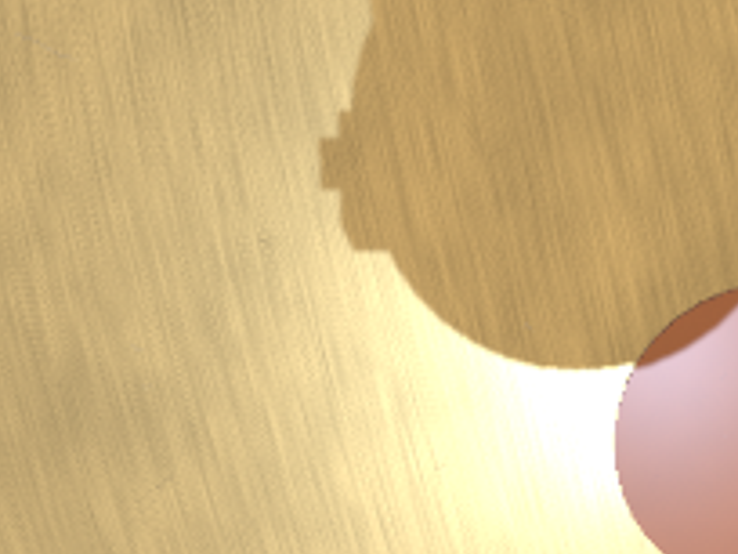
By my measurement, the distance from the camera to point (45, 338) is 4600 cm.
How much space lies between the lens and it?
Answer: About 33.2 cm, going by the photo. Is 4600 cm a typo?
